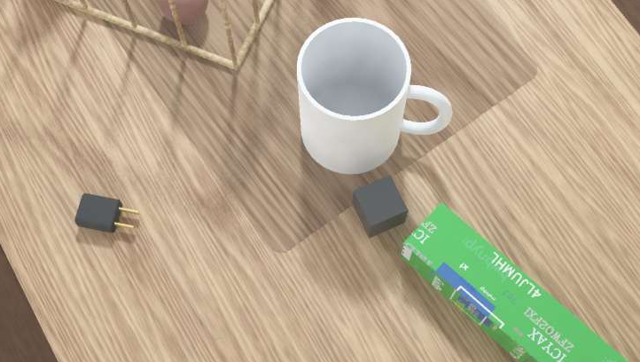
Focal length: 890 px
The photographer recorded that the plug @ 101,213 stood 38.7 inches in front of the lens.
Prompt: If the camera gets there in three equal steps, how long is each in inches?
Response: 12.9

